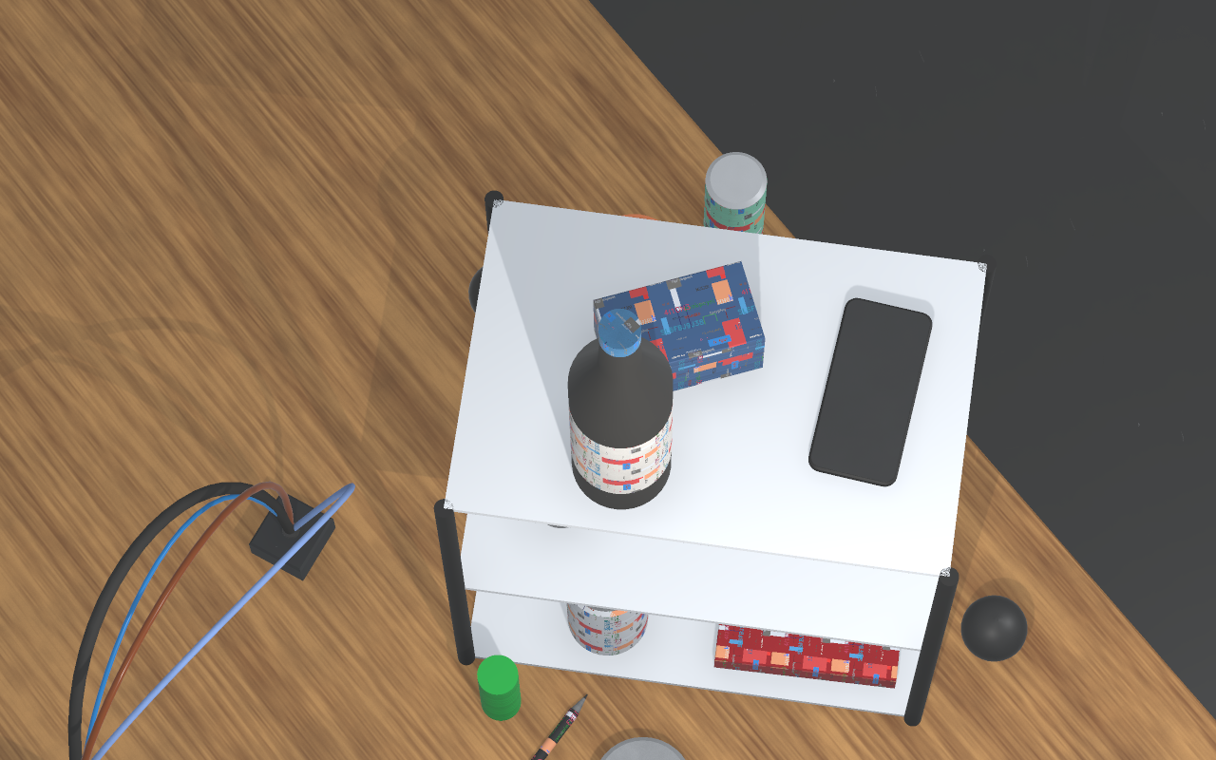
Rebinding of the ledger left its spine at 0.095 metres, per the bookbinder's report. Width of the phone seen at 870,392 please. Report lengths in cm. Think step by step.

Distance from the camera ≈ 309.7 cm
Opposite edges: (827, 381), (913, 402)
Size in pixels = √((913 - 827)² + (402 - 381)²) = 89 px
Focal length ≈ 4050 px
Actual size = distance from the camera · size in pixels / focal length = 309.7 · 89 / 4050 = 6.8 cm
